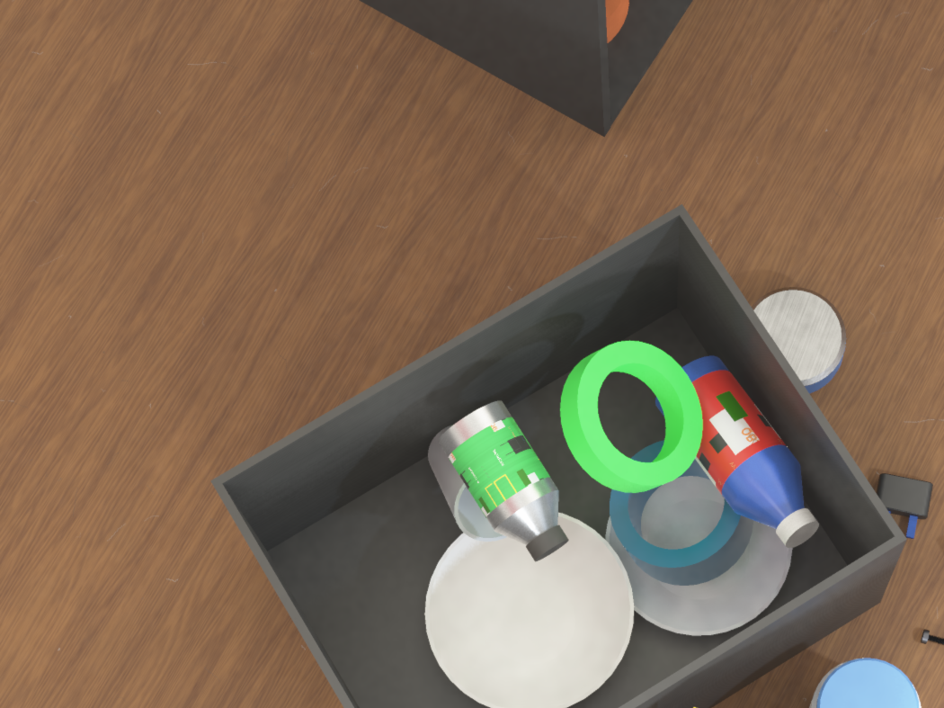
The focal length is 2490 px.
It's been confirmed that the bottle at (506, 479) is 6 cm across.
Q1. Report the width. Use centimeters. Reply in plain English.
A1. Width-wise, the bottle at (506, 479) comes in at 6 cm.

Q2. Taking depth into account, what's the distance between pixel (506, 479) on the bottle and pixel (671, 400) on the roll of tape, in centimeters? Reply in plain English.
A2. As the crow flies, pixel (506, 479) on the bottle to pixel (671, 400) on the roll of tape is 15 cm.

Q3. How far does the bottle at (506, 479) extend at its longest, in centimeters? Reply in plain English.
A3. The true length of the bottle at (506, 479), not its pixel size, is 13 cm.

